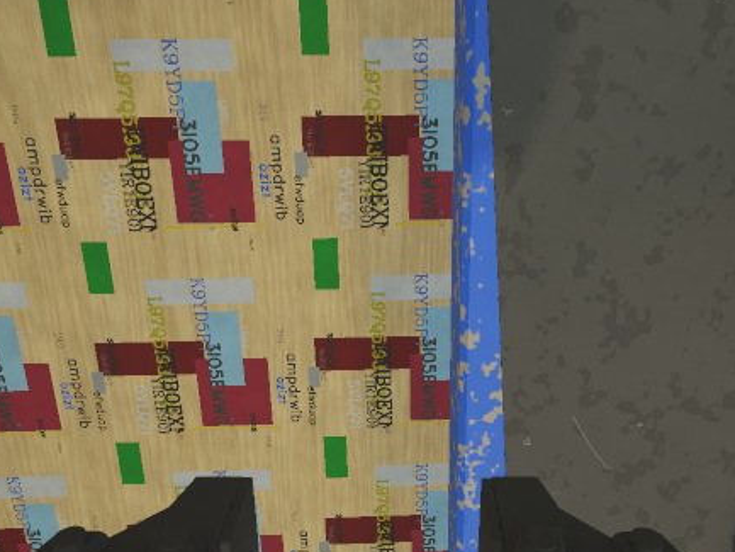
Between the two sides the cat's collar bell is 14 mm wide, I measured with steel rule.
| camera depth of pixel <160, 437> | 1217 mm |
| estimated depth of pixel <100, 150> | 1054 mm |
